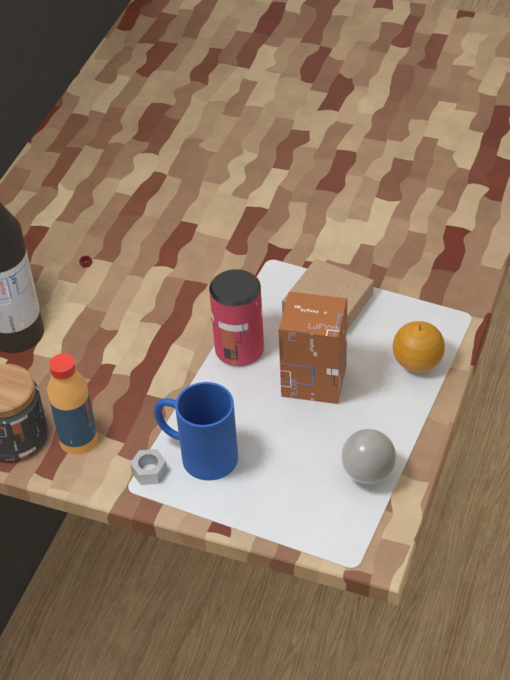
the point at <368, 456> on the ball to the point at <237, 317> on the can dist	0.26 m
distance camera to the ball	1.6 m
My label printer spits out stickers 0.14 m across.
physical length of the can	0.13 m
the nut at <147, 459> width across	0.04 m
